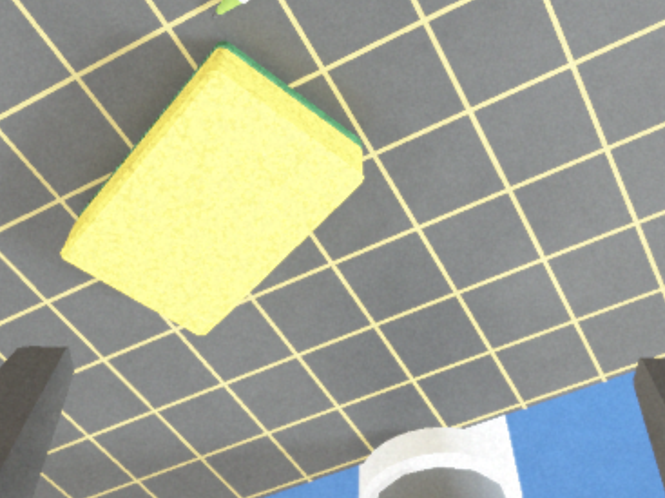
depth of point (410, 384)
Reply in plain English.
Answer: 418 millimeters, roughly.
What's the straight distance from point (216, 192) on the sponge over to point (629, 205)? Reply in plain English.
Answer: They're about 181 millimeters apart.
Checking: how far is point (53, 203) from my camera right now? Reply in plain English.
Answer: It's roughly 349 millimeters from the lens.
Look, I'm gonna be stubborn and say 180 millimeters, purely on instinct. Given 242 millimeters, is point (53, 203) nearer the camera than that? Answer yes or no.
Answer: No
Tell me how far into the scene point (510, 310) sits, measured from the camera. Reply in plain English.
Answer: I'd estimate 385 millimeters.
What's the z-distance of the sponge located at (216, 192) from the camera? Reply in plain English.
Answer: Around 309 millimeters.
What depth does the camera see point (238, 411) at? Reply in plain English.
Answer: It's roughly 432 millimeters from the lens.
